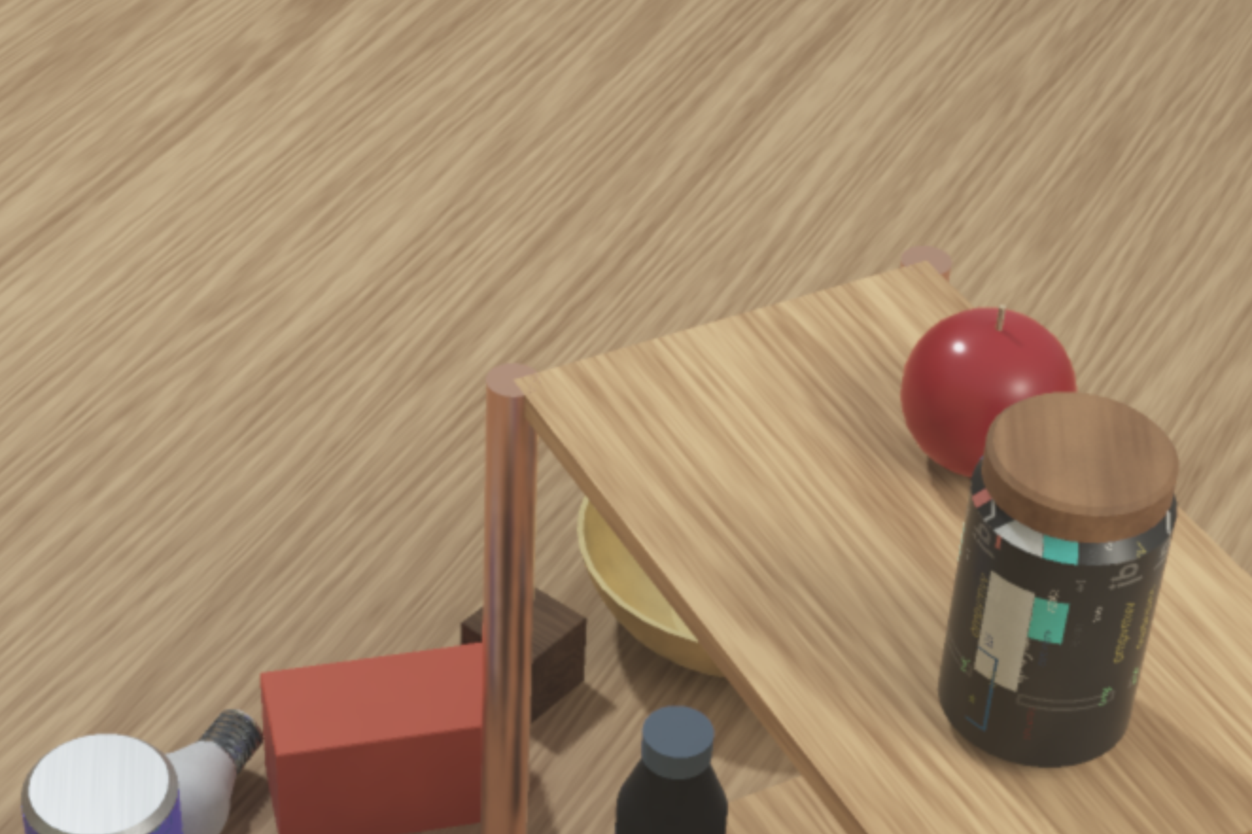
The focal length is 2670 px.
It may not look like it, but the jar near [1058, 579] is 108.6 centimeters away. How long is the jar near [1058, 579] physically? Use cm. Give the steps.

Distance: about 108.6 cm (your figure)
Edge pixels: (1013, 761), (1097, 396)
Apparent size = sqrt((1097 - 1013)^2 + (761 - 396)^2) = 375 px
Actual size = distance * apparent size / focal length = 108.6 * 375 / 2670 = 15.3 cm
